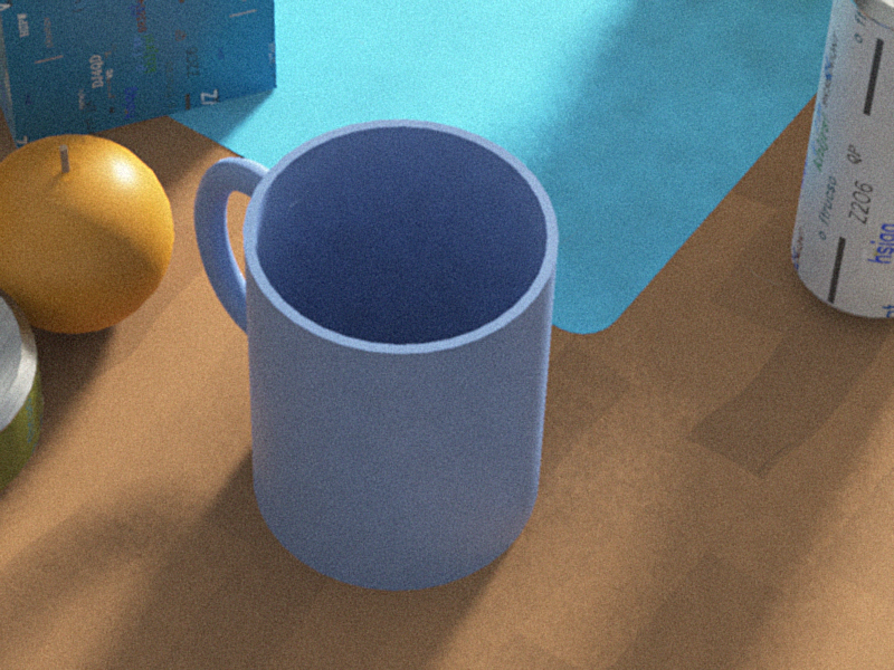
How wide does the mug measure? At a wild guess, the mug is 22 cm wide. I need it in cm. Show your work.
Depth ≈ 84.7 cm
Opposite edges: (249, 388), (551, 318)
Size in the image = √((551 − 249)² + (388 − 318)²) = 310 px
Focal length ≈ 2970 px
Physical size = depth × size in the image / focal length = 84.7 × 310 / 2970 = 8.8 cm
